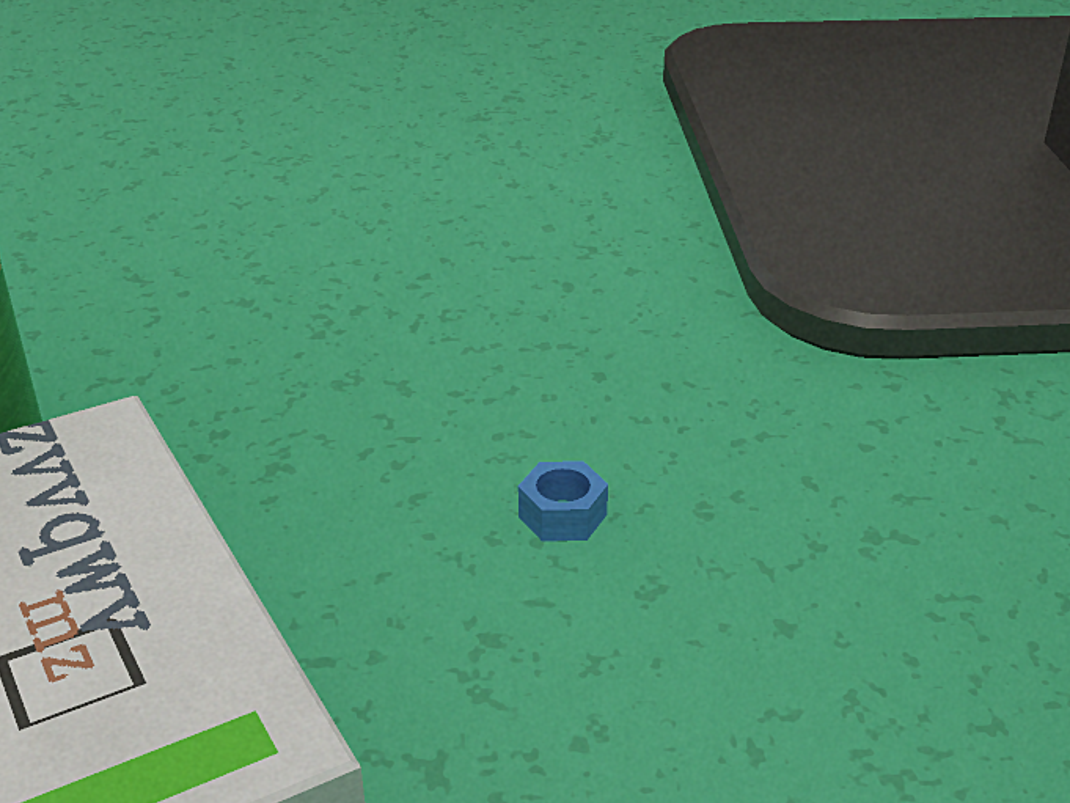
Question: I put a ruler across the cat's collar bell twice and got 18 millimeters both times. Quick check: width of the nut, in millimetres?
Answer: I'd say 14 millimeters.

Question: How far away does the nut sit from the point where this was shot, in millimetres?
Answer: Looks like 230 millimeters.

